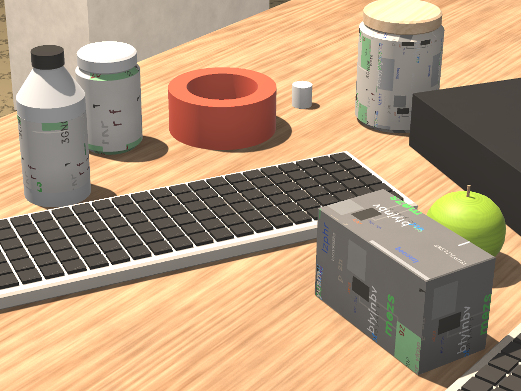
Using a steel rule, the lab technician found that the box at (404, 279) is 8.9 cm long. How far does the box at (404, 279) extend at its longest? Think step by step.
Physical size ≈ 8.9 cm (as stated)
Answer: 8.9 cm
